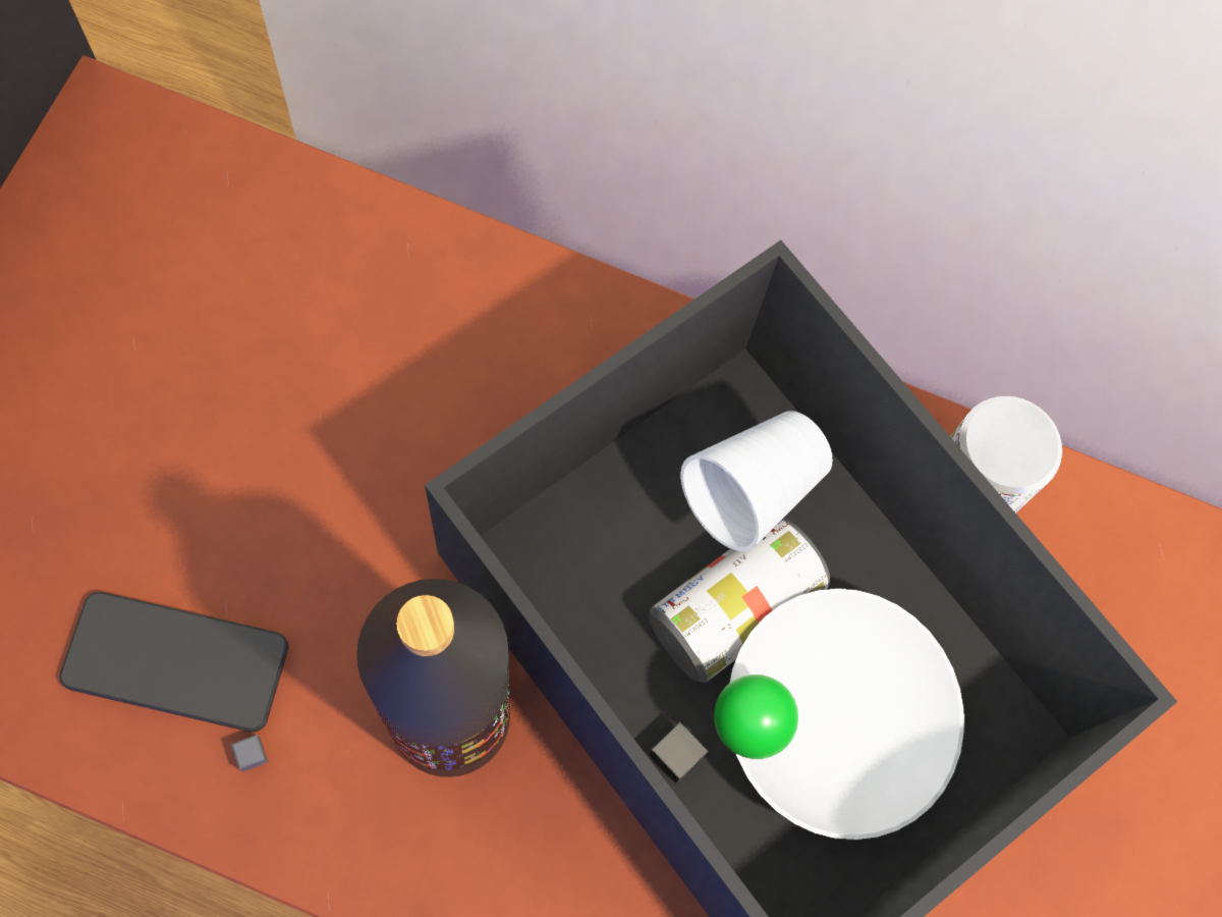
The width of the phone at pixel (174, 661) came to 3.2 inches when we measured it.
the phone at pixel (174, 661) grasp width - 3.2 inches.
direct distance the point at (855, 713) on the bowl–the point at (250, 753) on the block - 19 inches.
